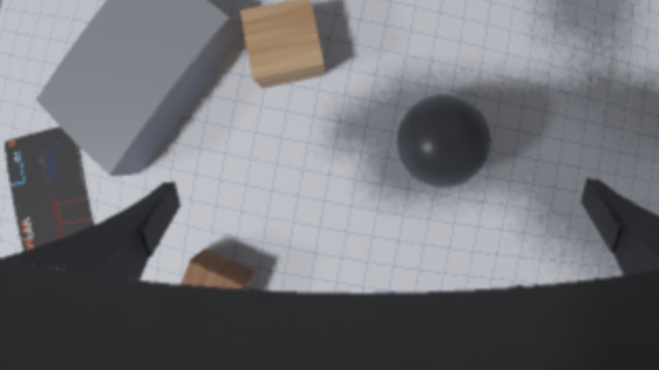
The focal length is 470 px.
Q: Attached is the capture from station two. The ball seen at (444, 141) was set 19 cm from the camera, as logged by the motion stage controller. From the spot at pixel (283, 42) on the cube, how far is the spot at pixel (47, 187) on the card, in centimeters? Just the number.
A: 15.8
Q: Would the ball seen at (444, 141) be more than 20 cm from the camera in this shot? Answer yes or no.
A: No
